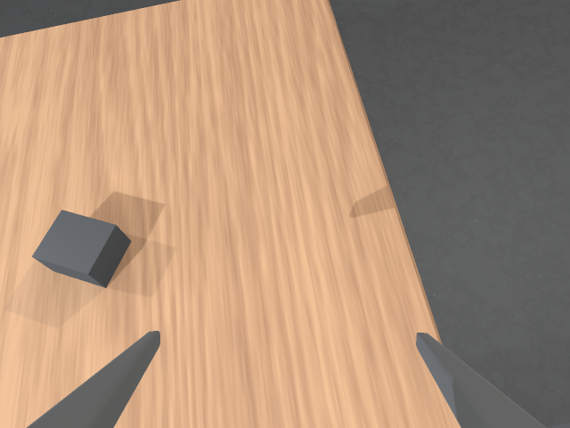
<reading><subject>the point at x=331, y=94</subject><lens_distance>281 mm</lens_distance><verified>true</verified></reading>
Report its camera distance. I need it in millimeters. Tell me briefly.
The distance between the lens and the point at x=331, y=94 is 281 mm.
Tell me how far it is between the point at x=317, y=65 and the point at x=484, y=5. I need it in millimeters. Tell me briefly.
The straight-line distance between the point at x=317, y=65 and the point at x=484, y=5 is 1397 mm.
